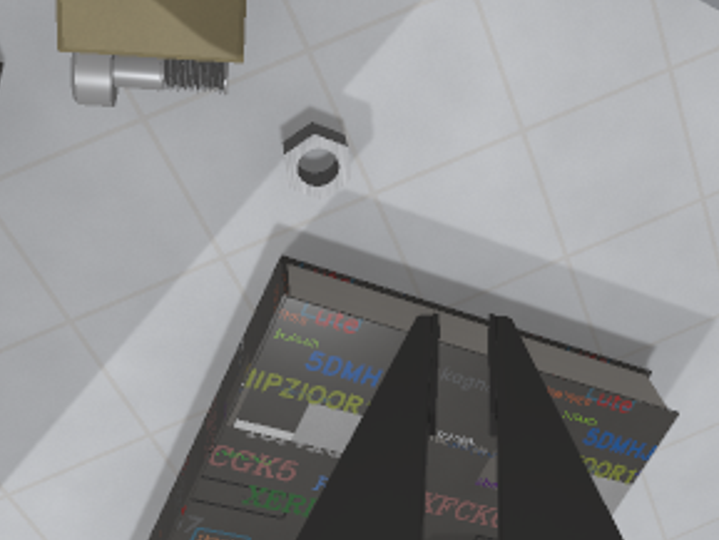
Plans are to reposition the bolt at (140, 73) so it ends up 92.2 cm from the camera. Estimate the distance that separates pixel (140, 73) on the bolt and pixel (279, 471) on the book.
Approx. 14.1 cm

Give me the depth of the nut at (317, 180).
Approx. 27.9 cm

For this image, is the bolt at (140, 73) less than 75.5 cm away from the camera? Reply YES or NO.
YES

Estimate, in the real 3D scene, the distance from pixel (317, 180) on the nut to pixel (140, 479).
Approx. 13.3 cm

